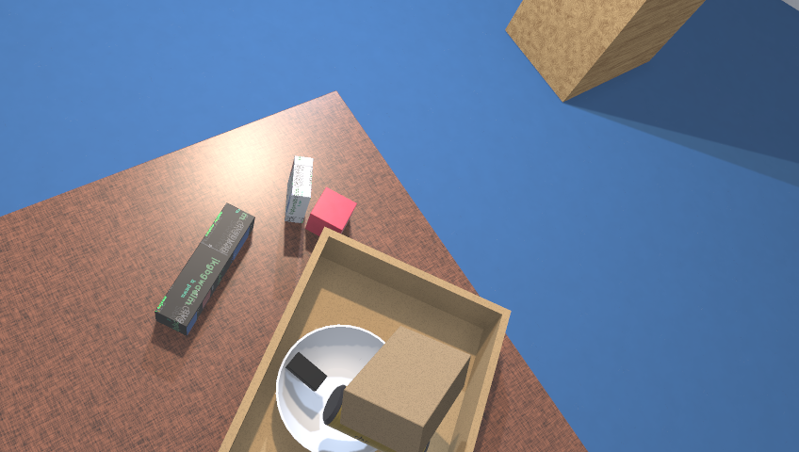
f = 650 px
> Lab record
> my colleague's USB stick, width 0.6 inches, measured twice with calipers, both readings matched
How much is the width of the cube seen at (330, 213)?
Around 2.1 inches, I'd say.
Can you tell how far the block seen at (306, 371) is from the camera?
Depth: 34.1 inches.
